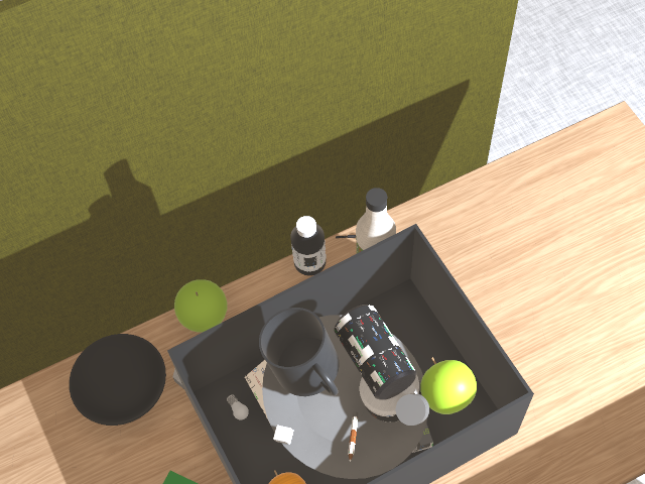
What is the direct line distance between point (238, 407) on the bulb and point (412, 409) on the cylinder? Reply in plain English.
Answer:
Around 0.9 feet, point to point.
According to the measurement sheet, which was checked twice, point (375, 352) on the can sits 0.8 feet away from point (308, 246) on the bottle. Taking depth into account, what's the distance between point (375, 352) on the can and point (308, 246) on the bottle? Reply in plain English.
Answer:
From what you told me, 0.8 feet.
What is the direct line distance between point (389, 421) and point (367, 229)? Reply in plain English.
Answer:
It comes to 0.9 feet.
